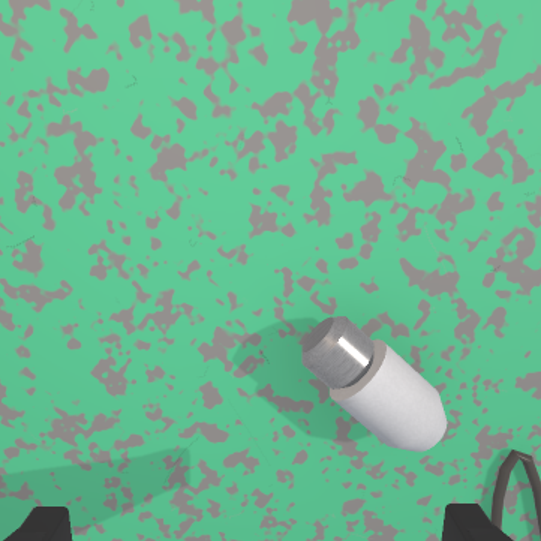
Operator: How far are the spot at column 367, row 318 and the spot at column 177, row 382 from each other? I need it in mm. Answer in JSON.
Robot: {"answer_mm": 55}
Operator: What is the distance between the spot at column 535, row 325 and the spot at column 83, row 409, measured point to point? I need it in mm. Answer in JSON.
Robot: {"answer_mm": 127}
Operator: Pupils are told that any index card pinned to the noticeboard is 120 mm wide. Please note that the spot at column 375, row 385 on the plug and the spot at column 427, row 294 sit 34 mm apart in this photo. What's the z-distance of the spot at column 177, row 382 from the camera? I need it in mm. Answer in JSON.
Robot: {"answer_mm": 134}
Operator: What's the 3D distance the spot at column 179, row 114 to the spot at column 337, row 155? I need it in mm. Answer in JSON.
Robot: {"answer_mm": 42}
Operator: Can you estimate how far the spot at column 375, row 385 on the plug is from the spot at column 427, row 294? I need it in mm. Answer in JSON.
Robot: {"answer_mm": 34}
